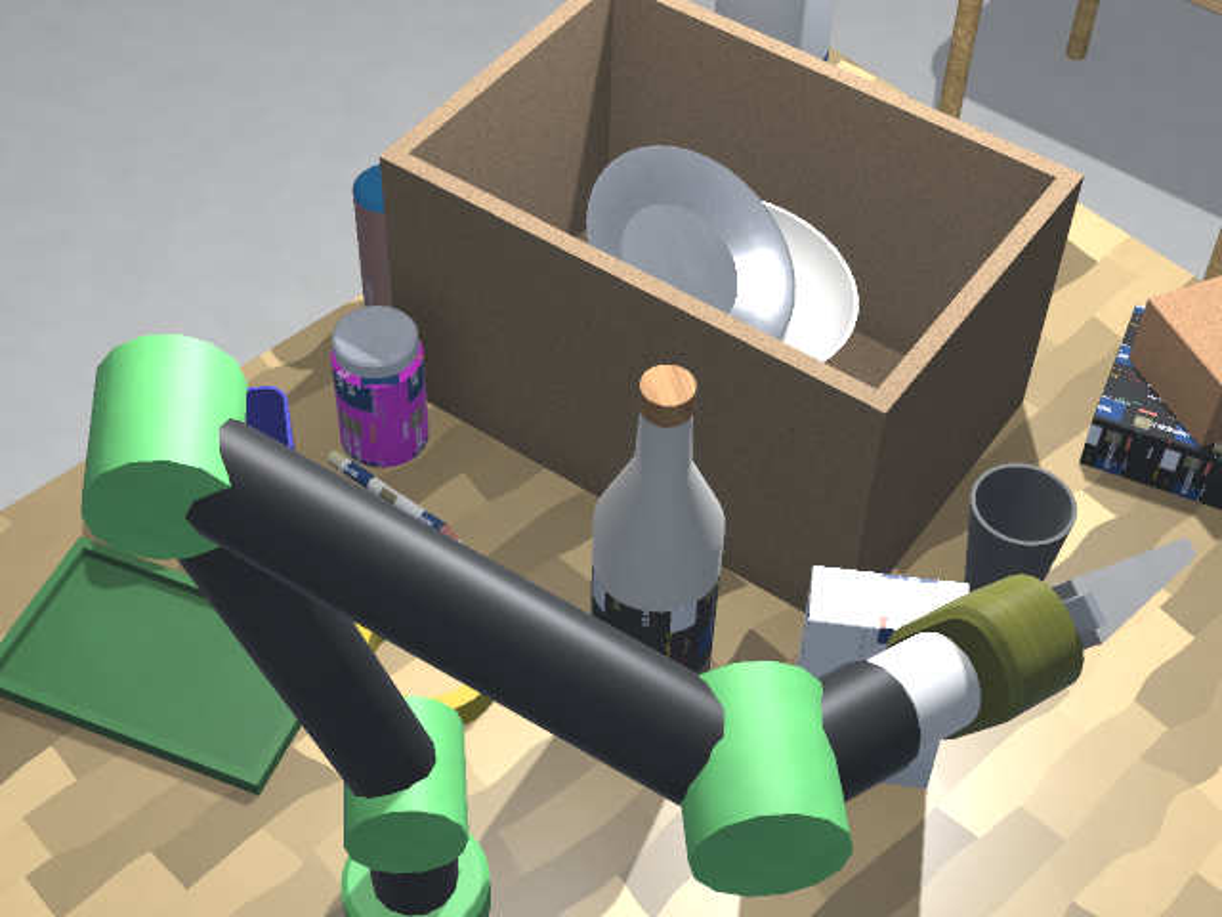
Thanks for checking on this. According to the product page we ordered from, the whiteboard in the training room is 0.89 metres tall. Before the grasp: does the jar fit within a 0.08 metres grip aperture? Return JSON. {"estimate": true}
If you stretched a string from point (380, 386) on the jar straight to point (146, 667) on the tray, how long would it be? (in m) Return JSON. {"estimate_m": 0.24}
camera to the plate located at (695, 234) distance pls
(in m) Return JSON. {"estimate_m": 1.38}
